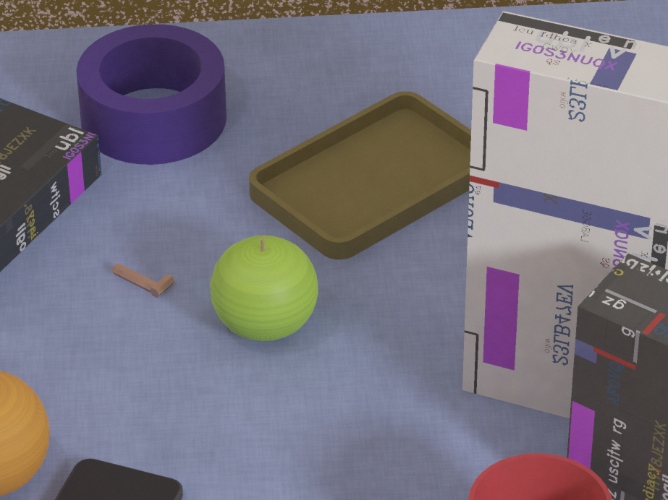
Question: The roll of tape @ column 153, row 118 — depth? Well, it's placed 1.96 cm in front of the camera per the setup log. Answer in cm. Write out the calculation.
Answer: 1.96 cm can't be right, so I'll go by the picture.
Real span ≈ 10.7 cm
Opposite edges: (79, 99), (225, 88)
Span in the image = sqrt((225 - 79)^2 + (99 - 88)^2) = 146 px
Focal length ≈ 2670 px
Depth = focal length * real span / span in the image = 2670 * 10.7 / 146 = 195.7 cm
